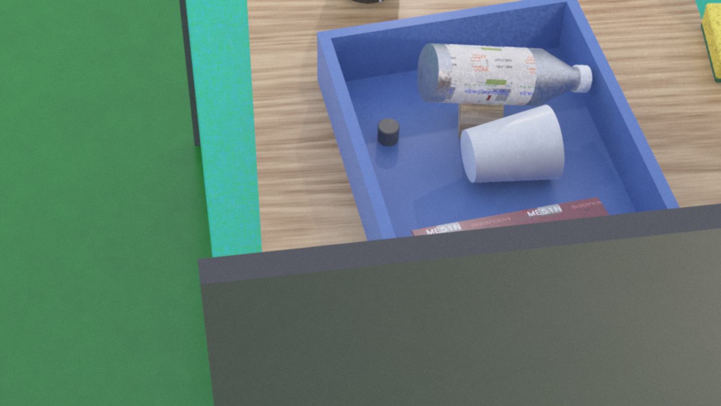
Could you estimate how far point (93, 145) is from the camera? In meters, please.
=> Approximately 2.61 metres
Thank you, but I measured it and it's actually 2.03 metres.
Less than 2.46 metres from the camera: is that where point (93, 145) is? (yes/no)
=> Yes
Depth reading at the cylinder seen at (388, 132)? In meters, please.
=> Approximately 1.22 metres
